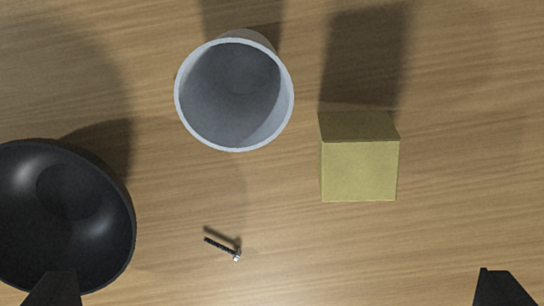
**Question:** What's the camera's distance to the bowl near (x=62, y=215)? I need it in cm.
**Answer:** 47.5 cm

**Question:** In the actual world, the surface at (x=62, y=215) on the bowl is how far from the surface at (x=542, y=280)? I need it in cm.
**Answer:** 46.6 cm

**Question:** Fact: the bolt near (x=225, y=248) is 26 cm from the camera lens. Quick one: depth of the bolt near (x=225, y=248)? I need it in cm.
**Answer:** 26 cm

